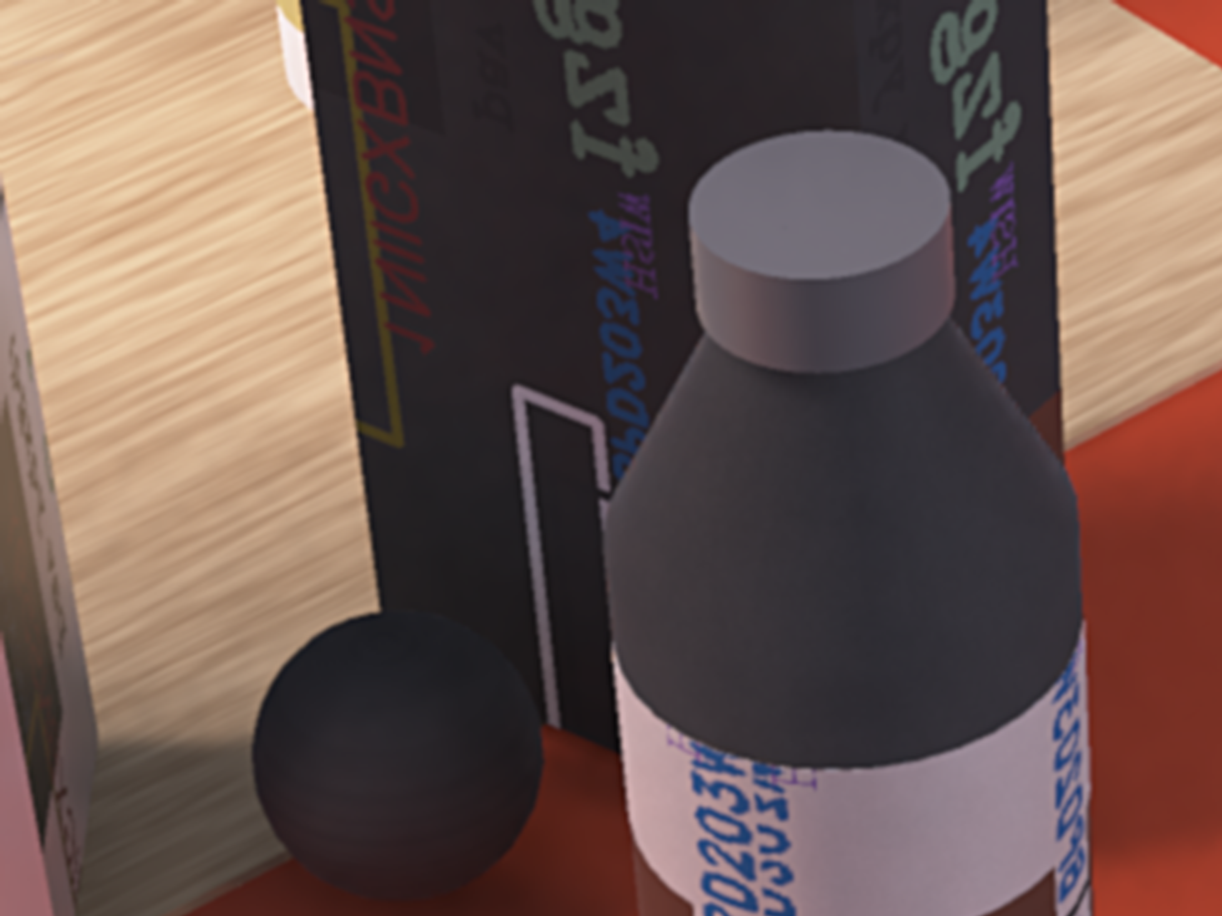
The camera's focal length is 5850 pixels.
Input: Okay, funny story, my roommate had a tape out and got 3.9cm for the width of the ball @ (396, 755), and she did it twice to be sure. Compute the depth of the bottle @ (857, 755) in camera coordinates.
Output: 68.3cm
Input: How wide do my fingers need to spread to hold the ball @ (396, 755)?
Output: 3.9cm
